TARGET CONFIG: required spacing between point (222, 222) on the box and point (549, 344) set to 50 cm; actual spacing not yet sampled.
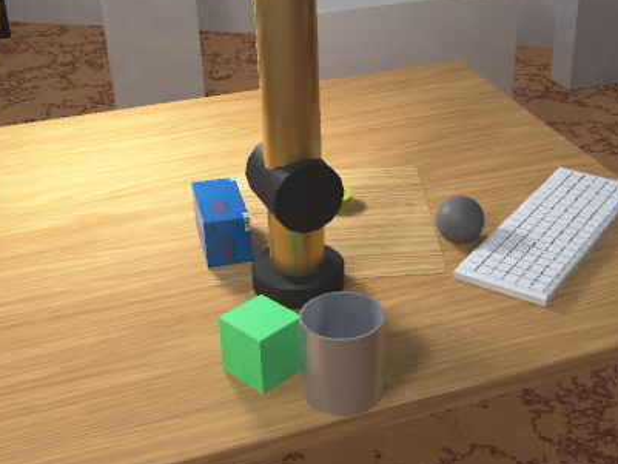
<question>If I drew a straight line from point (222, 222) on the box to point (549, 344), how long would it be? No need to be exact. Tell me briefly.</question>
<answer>Around 45 cm.</answer>
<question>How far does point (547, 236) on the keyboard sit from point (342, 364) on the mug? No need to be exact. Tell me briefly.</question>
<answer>That's roughly 45 cm.</answer>
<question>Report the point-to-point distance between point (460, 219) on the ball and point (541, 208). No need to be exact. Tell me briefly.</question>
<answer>About 16 cm, straight-line.</answer>
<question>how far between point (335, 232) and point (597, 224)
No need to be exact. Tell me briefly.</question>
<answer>Around 37 cm, point to point.</answer>
